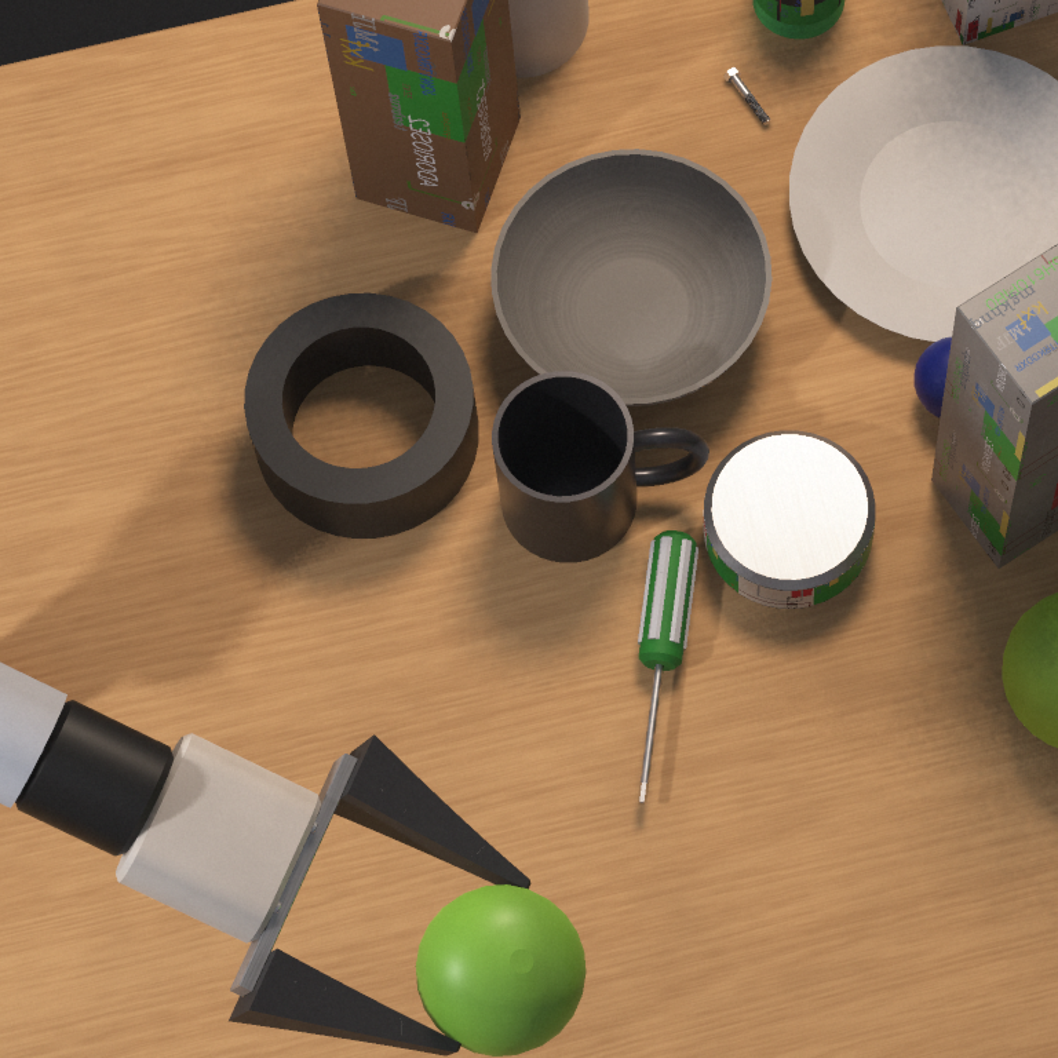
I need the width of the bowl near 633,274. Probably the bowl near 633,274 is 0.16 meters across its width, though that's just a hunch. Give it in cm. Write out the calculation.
Distance from the camera ≈ 187.3 cm
Opposite edges: (503, 226), (761, 320)
Size in pixels = √((761 - 503)² + (320 - 226)²) = 275 px
Focal length ≈ 3720 px
Physical size = distance from the camera · size in pixels / focal length = 187.3 · 275 / 3720 = 13.8 cm
